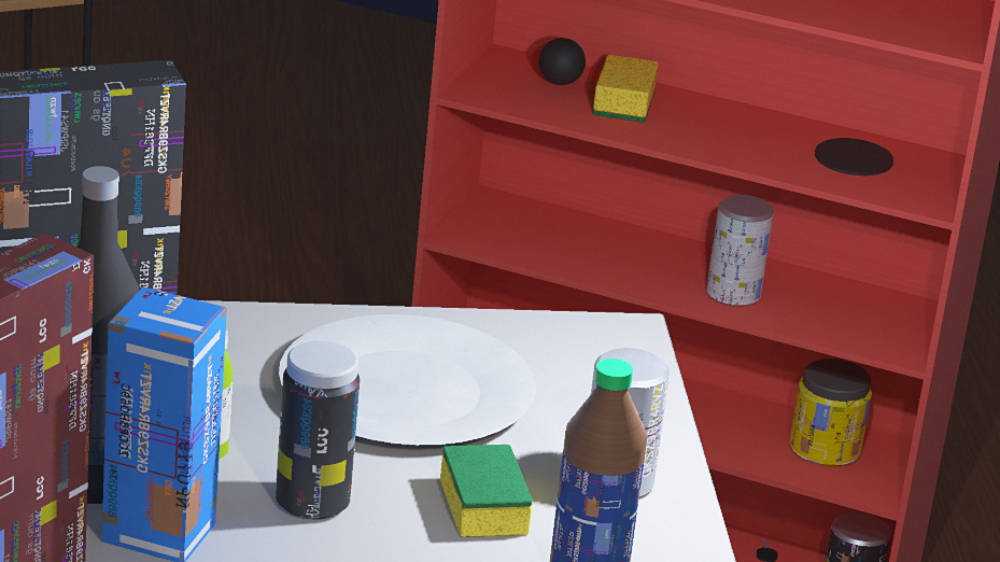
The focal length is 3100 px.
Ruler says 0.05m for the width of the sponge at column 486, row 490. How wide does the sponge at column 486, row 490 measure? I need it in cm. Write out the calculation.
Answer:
True size = 5.0 cm (your figure)
So the width is 5.0 cm.
